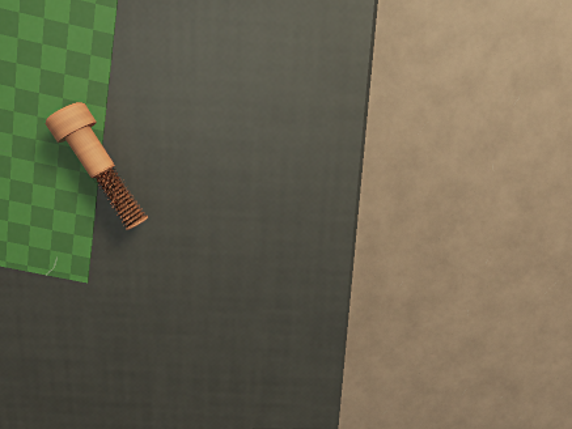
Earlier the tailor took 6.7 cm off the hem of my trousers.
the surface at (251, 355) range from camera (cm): 25.8
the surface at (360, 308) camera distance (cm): 104.1
